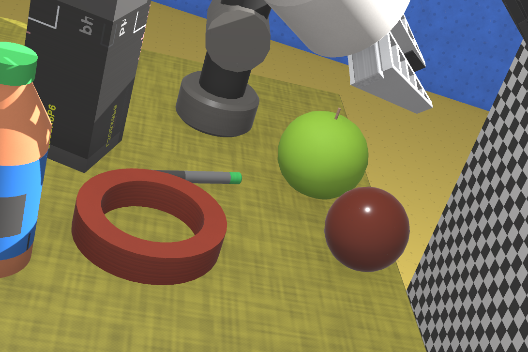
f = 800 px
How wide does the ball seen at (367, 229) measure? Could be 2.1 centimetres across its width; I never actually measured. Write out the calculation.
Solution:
Depth: about 61.2 cm
Opposite edges: (324, 229), (409, 229)
Span in the image = 409 - 324 = 85 px
True span = depth * span in the image / focal length = 61.2 * 85 / 800 = 6.5 cm
